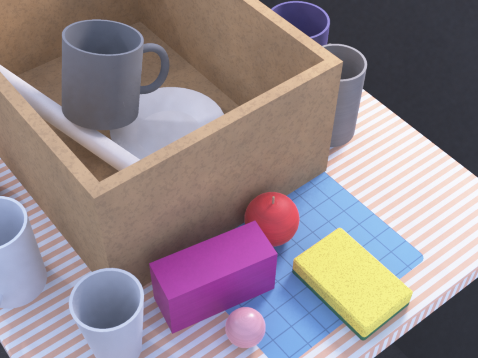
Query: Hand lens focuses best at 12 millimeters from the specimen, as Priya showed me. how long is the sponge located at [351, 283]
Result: 111 millimeters
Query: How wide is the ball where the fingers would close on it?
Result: 38 millimeters
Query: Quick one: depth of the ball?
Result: 686 millimeters
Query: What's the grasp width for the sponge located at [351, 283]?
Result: 74 millimeters
